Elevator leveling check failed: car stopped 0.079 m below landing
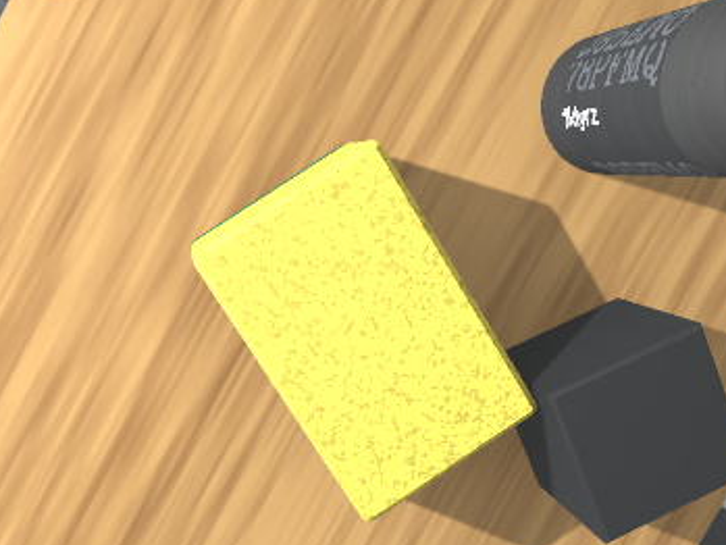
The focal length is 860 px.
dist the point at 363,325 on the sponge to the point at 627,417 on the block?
Roughly 0.075 m in a straight line.
